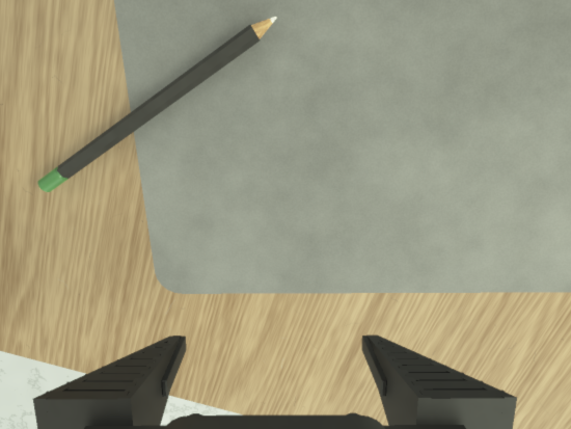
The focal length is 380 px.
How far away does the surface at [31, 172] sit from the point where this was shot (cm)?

about 19 centimeters

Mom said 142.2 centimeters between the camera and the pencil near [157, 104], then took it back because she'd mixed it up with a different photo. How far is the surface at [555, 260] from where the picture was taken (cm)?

about 20.7 centimeters

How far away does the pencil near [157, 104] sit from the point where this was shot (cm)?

about 17.1 centimeters

